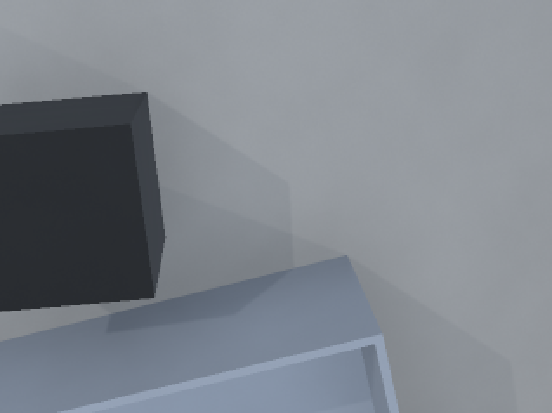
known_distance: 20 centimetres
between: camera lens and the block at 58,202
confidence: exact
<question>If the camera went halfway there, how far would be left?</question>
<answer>It works out to 10 centimetres.</answer>
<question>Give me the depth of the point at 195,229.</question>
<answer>Relative to the camera, the point at 195,229 sits at a depth of 25.9 centimetres.</answer>
